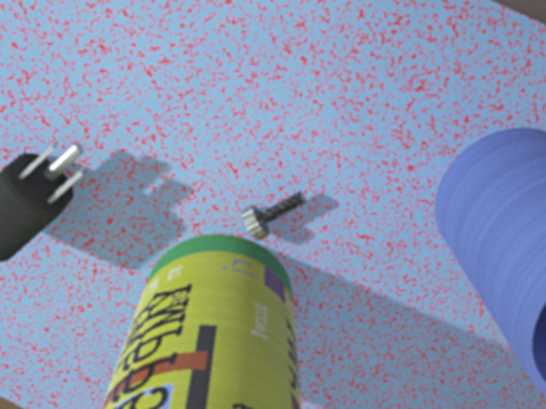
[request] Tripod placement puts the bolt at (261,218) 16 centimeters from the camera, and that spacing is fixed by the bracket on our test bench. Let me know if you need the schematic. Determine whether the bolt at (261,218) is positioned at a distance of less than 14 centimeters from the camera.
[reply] No.
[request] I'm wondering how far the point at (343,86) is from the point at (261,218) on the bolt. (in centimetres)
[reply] 4.5 centimeters.
